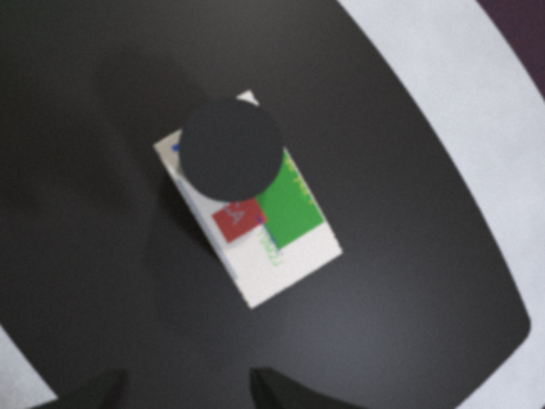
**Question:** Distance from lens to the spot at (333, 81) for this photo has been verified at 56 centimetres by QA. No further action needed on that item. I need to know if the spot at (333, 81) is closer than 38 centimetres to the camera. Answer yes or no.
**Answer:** no

